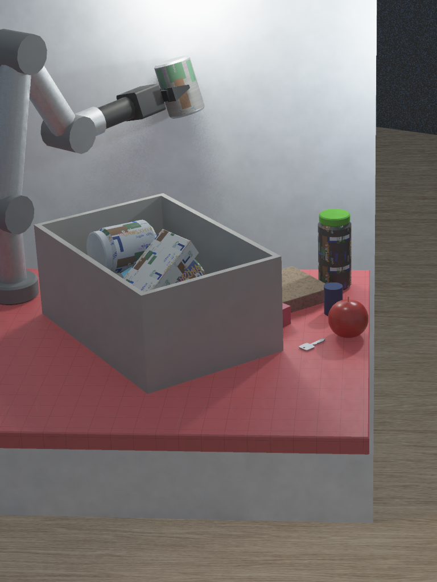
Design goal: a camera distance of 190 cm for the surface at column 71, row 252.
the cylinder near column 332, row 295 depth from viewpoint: 249 cm.
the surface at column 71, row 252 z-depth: 238 cm.
